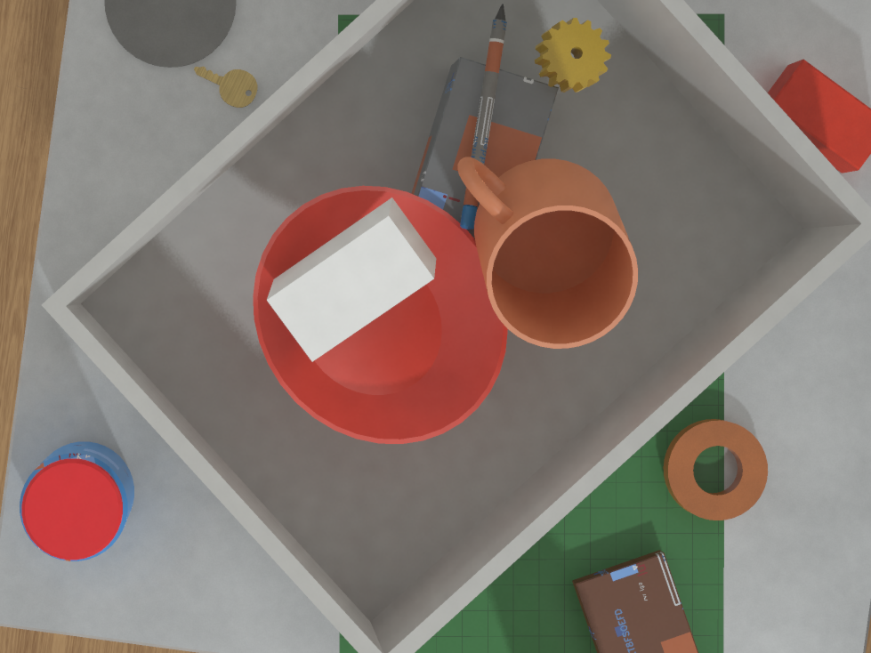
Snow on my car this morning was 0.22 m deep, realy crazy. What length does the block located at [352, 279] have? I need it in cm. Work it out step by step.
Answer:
Distance from the camera ≈ 165.8 cm
Edges: (285, 326), (418, 234)
Apparent size = √((418 - 285)² + (326 - 234)²) = 162 px
Focal length ≈ 2820 px
Actual size = distance from the camera × apparent size / focal length = 165.8 × 162 / 2820 = 9.5 cm
